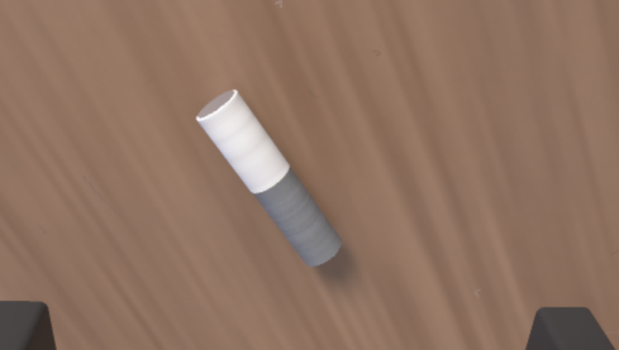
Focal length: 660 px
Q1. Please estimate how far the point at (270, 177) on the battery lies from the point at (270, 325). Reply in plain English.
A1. ~4.9 cm

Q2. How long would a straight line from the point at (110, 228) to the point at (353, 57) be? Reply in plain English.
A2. About 7 cm.

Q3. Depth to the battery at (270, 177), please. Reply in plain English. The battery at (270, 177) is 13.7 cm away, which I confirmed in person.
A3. That's given as 13.7 cm.

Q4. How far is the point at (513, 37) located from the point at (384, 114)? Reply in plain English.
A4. Straight line: 3 cm.

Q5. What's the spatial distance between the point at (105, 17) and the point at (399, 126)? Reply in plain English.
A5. 6.5 cm

